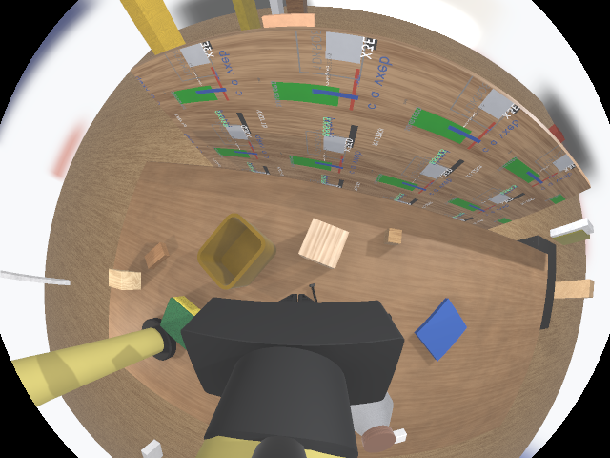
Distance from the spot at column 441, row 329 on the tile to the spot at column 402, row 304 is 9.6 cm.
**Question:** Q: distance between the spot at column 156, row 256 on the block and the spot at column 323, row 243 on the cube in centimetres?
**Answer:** I get 31.9 cm.

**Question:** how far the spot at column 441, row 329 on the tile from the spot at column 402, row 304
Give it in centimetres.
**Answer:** I get 9.6 cm.

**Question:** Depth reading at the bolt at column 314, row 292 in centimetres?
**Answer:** Depth: 29.7 cm.

